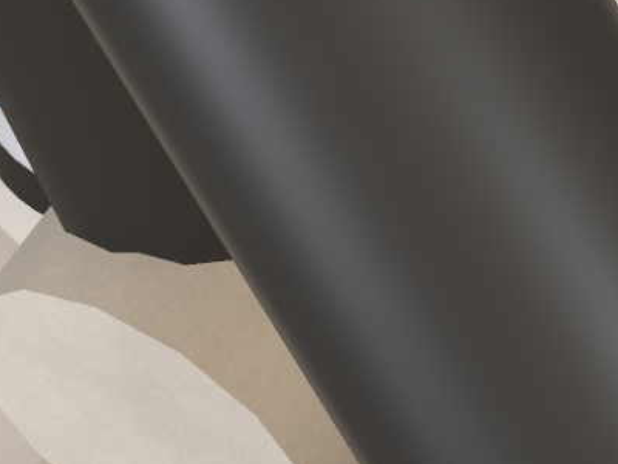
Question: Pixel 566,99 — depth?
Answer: 34.5 centimeters

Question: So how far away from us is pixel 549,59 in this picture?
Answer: 34.5 centimeters

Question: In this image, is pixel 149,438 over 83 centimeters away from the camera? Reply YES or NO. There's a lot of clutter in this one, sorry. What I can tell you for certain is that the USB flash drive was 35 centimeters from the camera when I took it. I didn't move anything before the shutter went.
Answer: NO

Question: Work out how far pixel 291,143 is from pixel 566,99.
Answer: 2.9 centimeters

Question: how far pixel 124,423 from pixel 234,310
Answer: 3.5 centimeters

